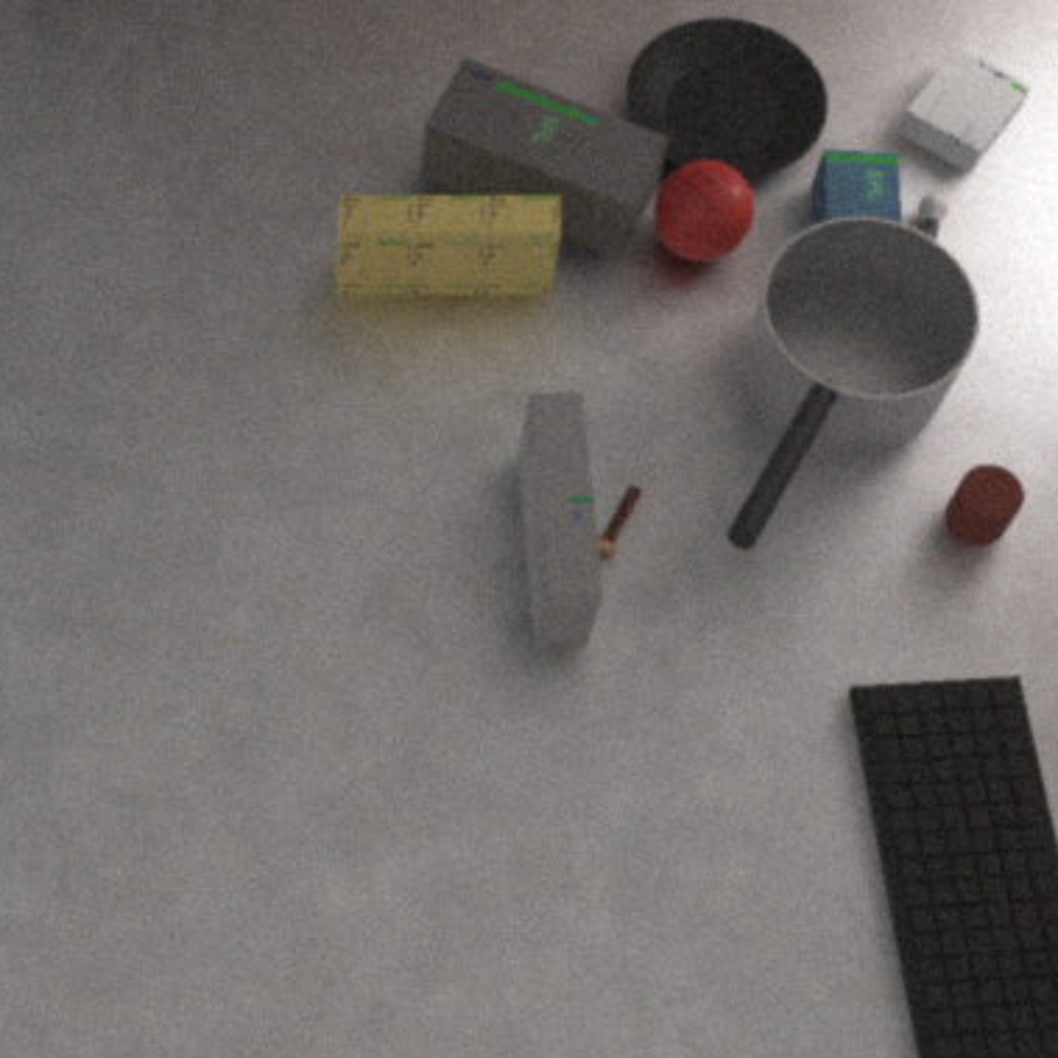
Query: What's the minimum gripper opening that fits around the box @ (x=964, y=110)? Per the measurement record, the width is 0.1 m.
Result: 0.1 m
